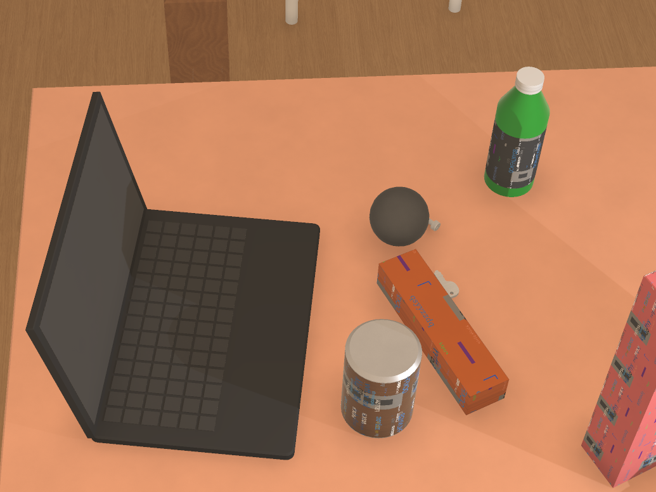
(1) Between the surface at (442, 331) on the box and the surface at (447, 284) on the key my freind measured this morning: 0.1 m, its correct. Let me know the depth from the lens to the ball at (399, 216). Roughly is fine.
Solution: 1.5 m
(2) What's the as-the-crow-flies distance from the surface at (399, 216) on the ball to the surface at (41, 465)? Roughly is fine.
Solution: 0.5 m
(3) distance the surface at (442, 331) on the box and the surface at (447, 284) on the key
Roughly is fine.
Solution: 0.1 m
